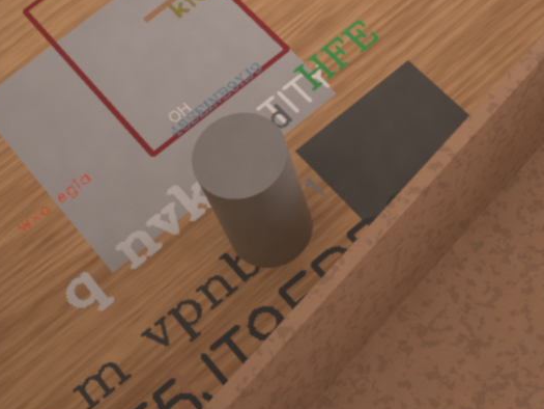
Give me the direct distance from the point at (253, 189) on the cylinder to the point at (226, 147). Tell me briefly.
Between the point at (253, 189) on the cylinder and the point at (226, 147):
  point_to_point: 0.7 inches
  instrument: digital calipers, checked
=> From what you told me, 0.7 inches.
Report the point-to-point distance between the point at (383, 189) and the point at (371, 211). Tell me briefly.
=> It comes to 0.4 inches.
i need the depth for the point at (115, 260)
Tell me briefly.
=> It's 16 inches away.
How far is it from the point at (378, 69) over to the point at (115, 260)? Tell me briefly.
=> Straight line: 4.8 inches.
